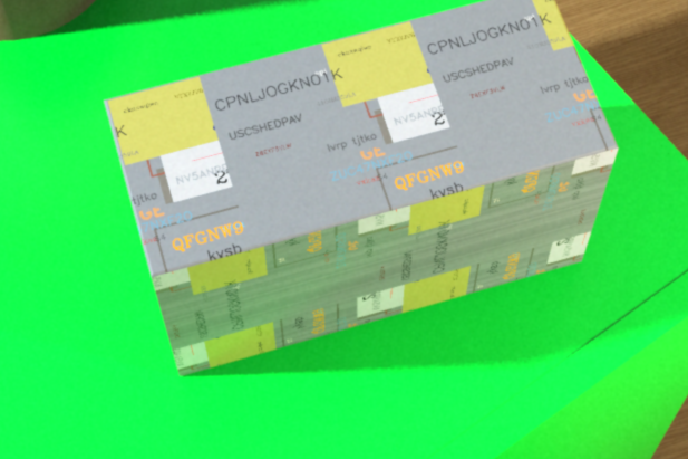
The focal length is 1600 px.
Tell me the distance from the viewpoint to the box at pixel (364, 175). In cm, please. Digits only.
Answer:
50.6
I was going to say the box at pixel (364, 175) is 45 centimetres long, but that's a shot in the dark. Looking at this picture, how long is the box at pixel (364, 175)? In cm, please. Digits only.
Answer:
15.3
